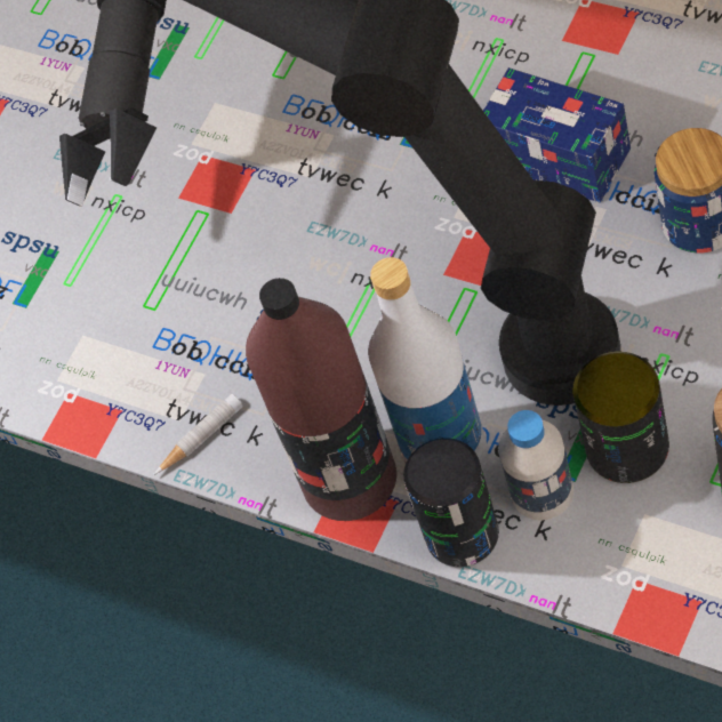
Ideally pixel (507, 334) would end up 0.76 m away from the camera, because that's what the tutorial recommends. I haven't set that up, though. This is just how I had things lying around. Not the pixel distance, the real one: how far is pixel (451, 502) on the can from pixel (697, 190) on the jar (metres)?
about 0.38 meters
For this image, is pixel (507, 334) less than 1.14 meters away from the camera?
no
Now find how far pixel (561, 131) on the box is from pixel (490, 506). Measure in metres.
about 0.39 meters
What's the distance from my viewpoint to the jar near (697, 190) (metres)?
about 2.28 meters
